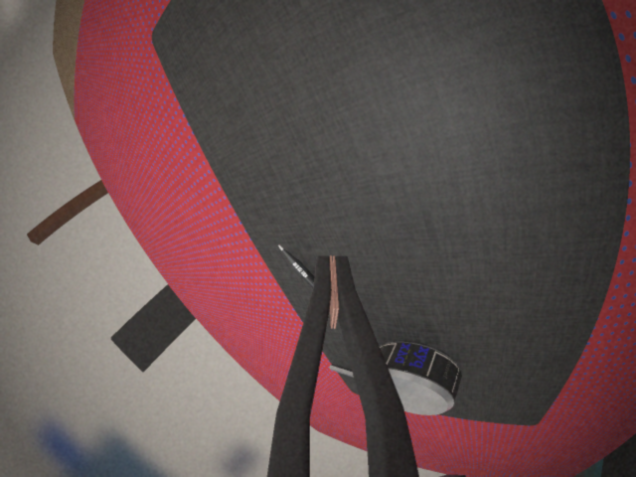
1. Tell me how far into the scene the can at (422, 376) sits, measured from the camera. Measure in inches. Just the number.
6.4
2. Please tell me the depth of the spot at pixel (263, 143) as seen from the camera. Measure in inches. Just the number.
6.1
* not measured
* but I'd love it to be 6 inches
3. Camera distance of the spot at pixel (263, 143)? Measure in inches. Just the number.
6.1
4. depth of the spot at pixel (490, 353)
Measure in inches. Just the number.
6.1
